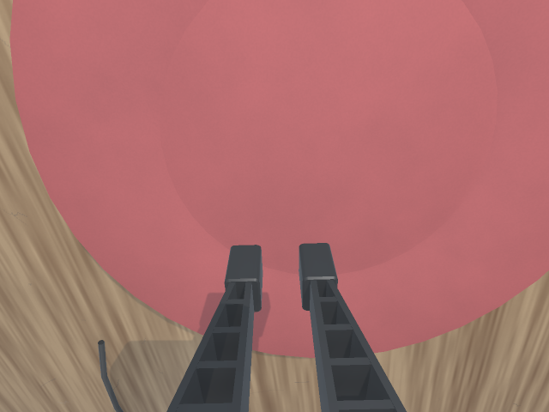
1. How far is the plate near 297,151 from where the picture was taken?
0.154 meters
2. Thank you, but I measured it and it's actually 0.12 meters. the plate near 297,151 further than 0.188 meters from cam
Nope
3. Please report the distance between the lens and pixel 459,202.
0.127 meters
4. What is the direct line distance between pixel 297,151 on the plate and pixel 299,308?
0.07 meters
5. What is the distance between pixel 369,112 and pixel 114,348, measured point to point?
0.169 meters
